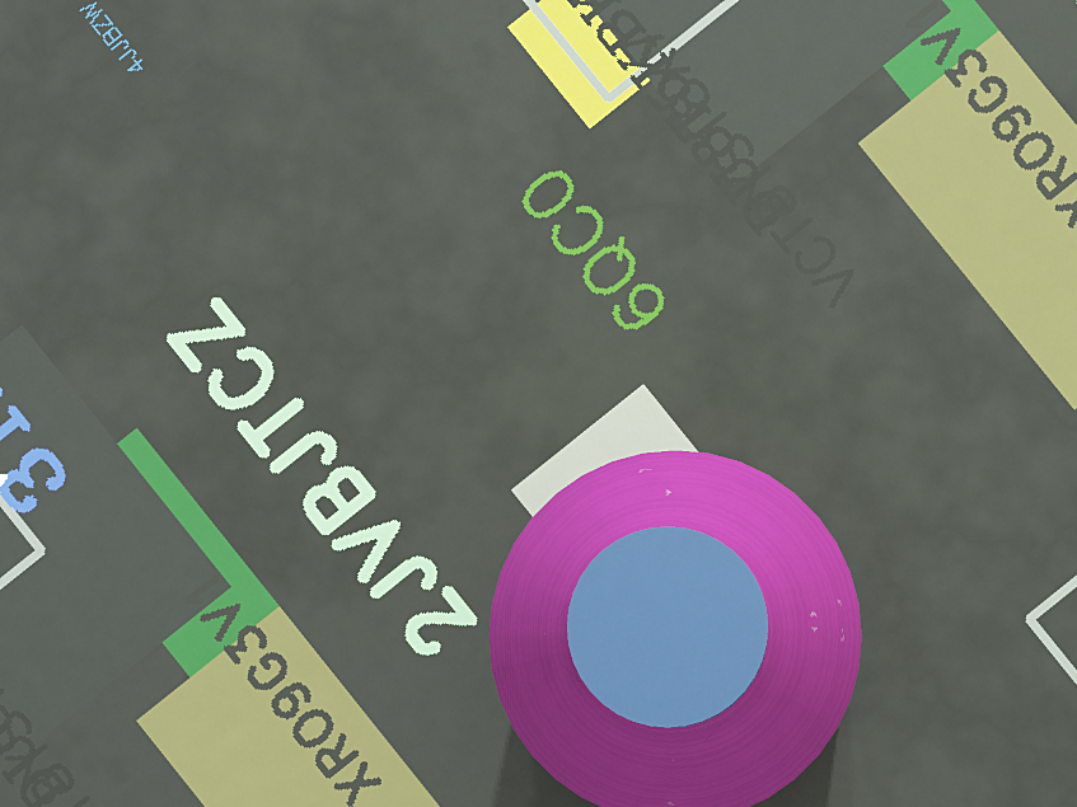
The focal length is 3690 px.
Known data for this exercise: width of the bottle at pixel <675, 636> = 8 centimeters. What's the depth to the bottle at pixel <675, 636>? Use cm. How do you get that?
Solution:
Real size = 8.0 cm, as given
Edge pixels: (544, 767), (805, 506)
Size in the image = √((805 - 544)² + (767 - 506)²) = 369 px
Distance from the camera = focal length × real size / size in the image = 3690 × 8.0 / 369 = 80.0 cm
